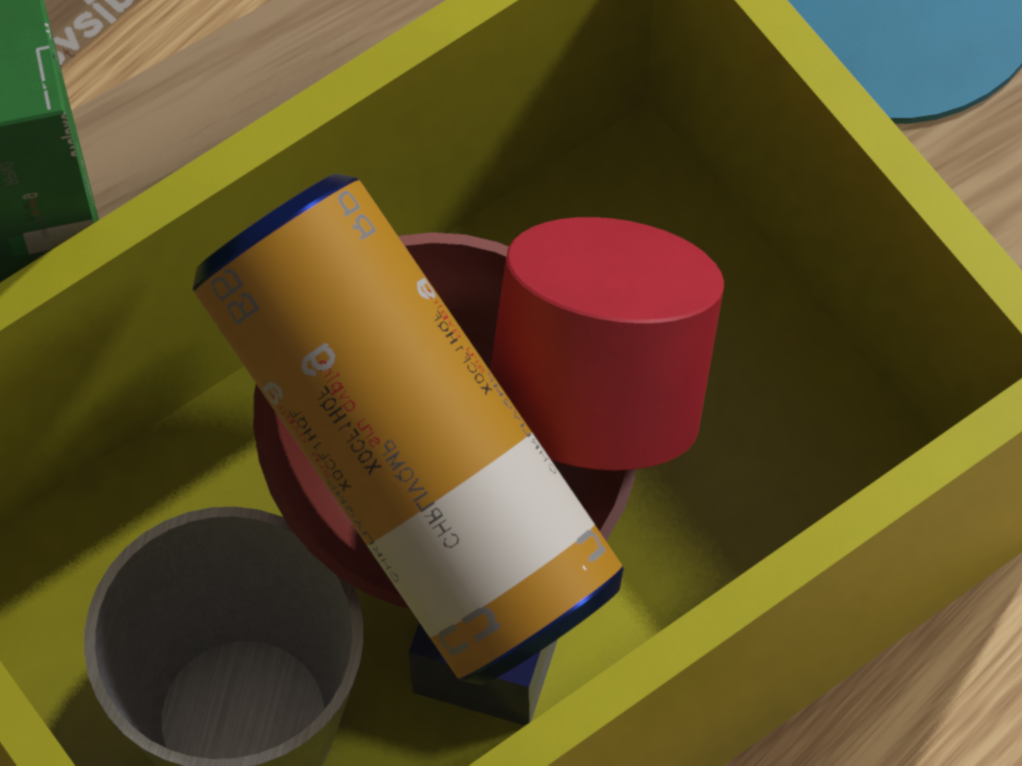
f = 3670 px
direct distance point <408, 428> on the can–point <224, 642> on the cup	16 cm
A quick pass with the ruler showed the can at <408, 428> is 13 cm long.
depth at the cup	106 cm
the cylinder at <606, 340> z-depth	95 cm
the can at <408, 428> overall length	13 cm
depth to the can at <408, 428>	93 cm
